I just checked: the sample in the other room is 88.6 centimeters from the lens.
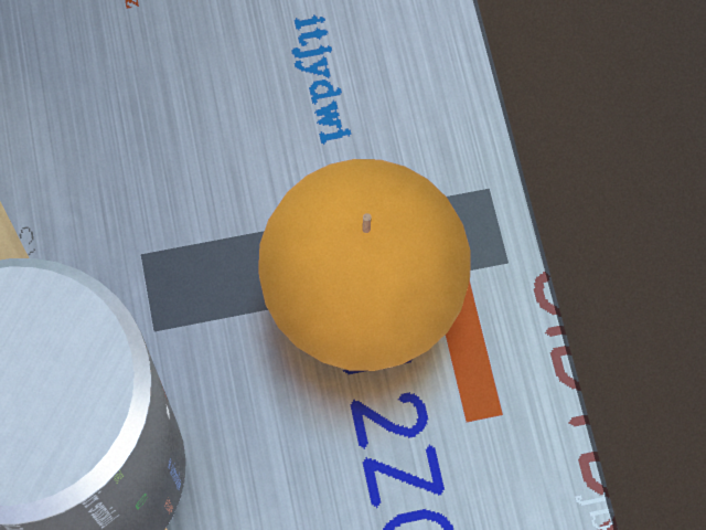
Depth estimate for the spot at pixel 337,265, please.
~46.9 centimeters

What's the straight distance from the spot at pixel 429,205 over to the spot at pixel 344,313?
~4.4 centimeters

